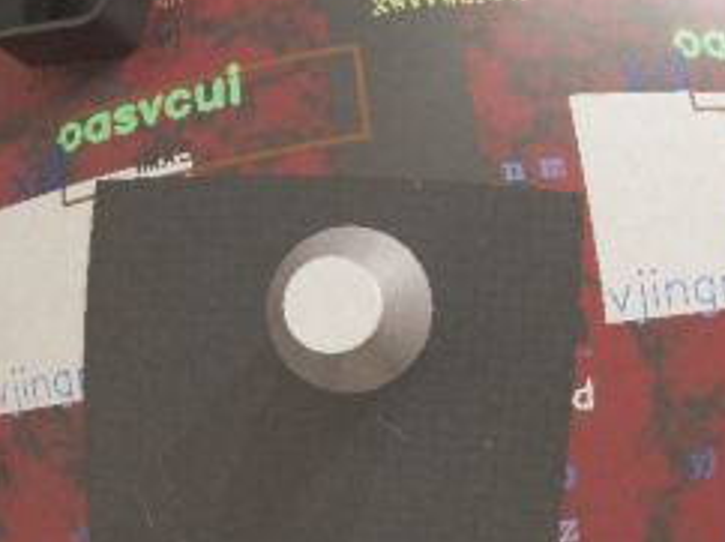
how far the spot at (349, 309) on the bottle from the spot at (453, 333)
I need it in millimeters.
141 millimetres

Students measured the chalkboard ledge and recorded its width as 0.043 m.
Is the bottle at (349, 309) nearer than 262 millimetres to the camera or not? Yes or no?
yes

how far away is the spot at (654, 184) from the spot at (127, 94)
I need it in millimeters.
318 millimetres

